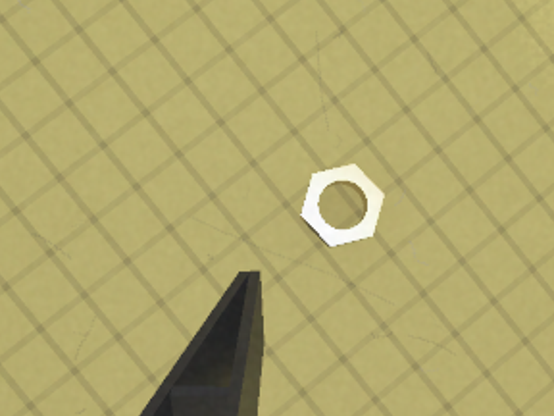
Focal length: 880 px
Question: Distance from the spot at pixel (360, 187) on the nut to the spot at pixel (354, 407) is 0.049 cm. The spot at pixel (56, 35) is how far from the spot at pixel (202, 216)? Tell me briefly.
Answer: They're about 0.051 m apart.

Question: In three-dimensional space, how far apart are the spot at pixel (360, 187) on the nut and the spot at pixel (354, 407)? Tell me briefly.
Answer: 0.049 cm can't be right. It looks like about 0.049 m.

